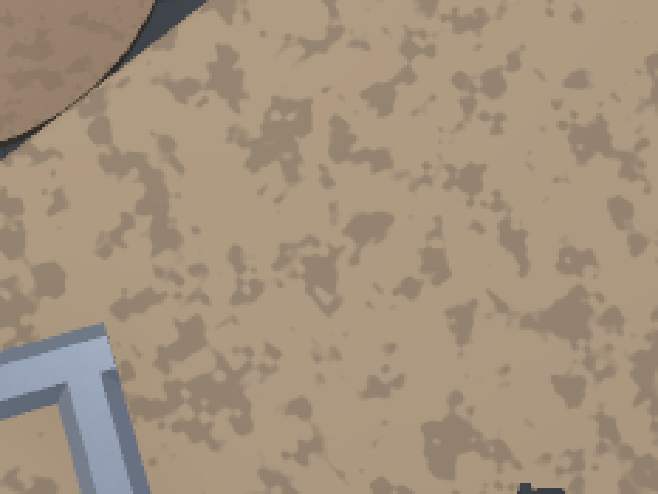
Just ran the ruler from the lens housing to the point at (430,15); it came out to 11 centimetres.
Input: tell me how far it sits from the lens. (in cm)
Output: 11 centimetres
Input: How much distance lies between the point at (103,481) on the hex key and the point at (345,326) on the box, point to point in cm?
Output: 2.6 centimetres
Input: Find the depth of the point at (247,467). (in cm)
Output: 10 centimetres
